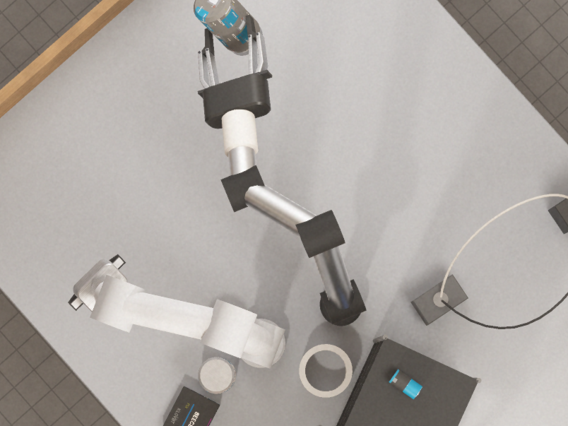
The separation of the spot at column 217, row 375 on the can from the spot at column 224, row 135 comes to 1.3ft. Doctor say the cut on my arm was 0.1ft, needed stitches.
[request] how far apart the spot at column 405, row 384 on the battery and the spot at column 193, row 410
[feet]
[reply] 1.7ft
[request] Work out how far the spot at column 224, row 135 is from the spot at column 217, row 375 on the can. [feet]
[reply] 1.3ft
